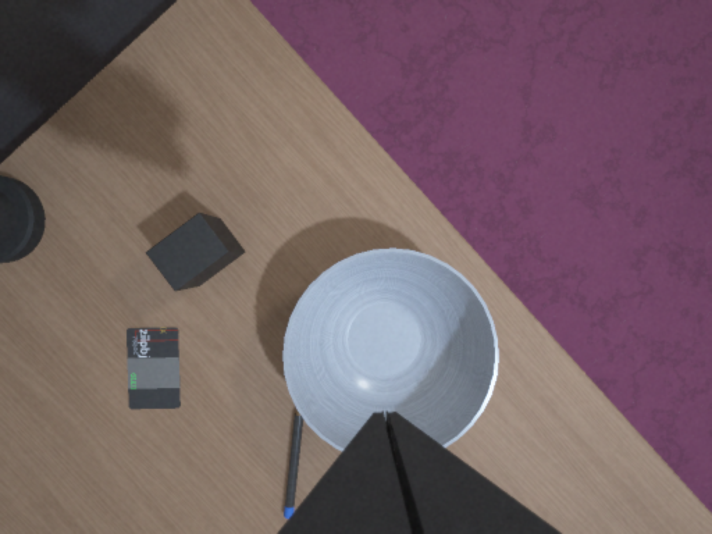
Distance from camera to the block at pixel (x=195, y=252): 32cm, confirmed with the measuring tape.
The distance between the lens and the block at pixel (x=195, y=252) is 32cm.
